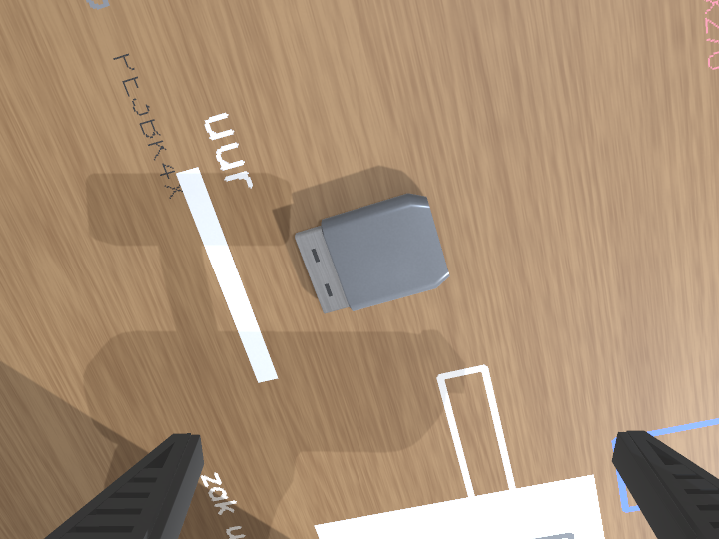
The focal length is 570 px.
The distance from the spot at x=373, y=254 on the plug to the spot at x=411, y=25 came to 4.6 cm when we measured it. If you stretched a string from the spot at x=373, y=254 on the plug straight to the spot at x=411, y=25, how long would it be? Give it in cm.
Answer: I get 4.6 cm.
